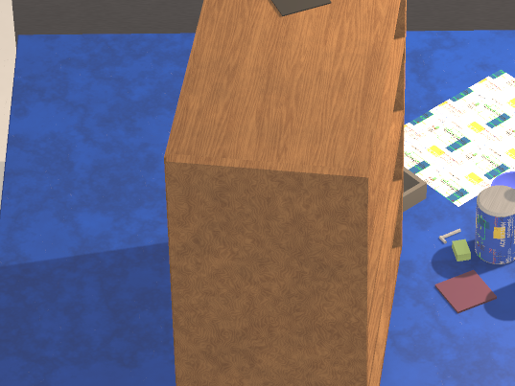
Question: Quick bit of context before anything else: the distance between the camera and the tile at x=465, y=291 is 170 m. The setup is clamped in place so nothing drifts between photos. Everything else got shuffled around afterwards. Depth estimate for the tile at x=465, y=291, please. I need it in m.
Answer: Roughly 4.73 m. The 170 m figure must have the wrong number or unit.

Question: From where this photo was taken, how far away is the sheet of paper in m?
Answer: approximately 5.01 m

